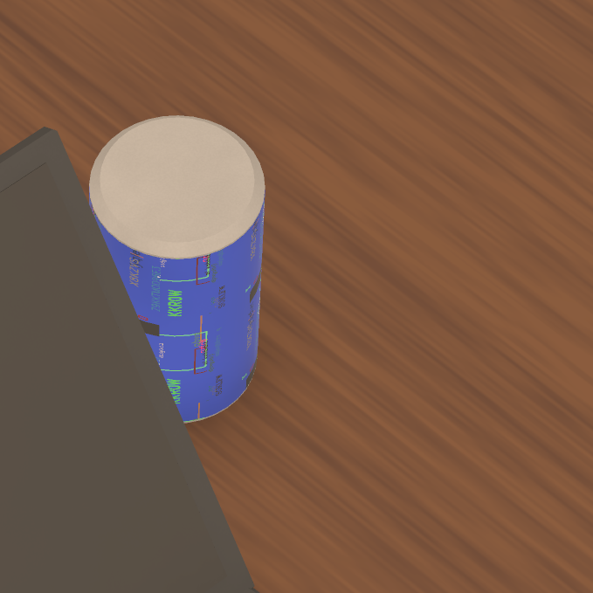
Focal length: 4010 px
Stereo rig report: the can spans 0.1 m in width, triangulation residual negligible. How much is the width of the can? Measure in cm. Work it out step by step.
Physical size ≈ 10.0 cm (as stated)
So the width is 10.0 cm.
